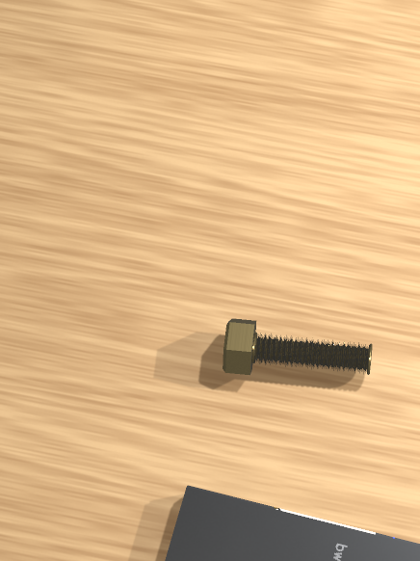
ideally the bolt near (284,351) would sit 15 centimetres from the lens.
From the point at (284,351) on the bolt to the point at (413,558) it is 8.8 centimetres.
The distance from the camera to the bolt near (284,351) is 62.5 centimetres.
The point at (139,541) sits 61.1 centimetres from the camera.
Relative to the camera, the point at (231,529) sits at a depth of 60.1 centimetres.
